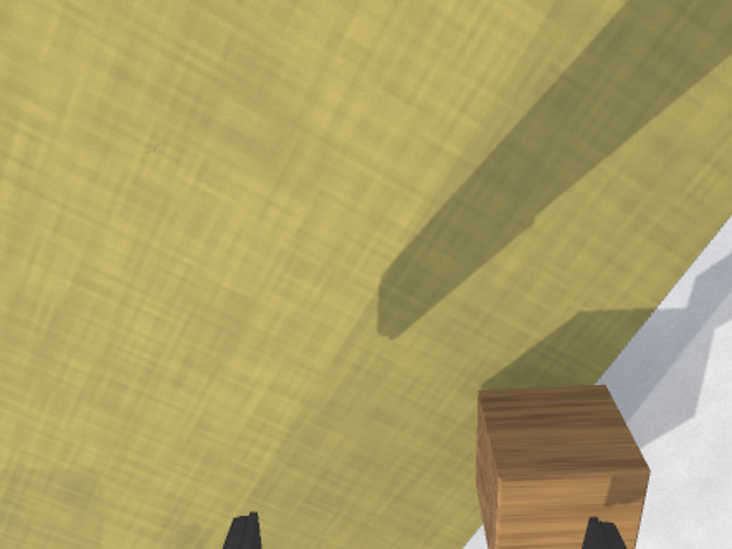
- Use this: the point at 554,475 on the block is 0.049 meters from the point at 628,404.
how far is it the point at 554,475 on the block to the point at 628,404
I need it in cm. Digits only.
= 4.9
